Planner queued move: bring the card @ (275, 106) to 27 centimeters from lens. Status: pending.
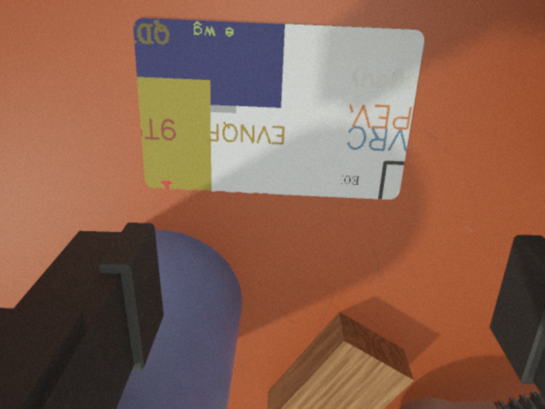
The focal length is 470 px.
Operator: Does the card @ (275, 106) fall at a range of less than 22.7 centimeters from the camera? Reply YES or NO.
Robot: YES
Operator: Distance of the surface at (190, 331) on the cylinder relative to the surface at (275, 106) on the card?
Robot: Straight line: 7.2 centimeters.
